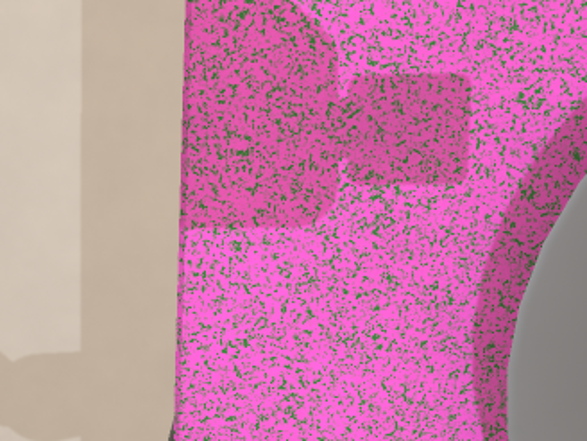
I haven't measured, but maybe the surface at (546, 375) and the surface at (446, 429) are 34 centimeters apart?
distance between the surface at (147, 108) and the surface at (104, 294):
26 centimeters
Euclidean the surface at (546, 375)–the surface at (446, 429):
4 centimeters
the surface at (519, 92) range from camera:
23 centimeters
